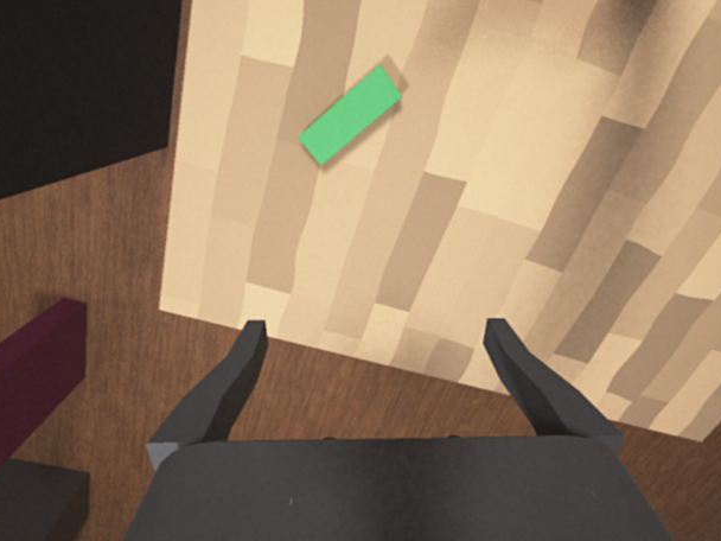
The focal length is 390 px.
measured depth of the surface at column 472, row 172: 0.427 m
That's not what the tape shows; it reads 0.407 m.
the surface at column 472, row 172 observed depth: 0.407 m
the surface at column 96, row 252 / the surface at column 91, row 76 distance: 0.72 m
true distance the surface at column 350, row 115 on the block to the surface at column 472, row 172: 0.142 m
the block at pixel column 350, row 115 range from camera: 0.362 m
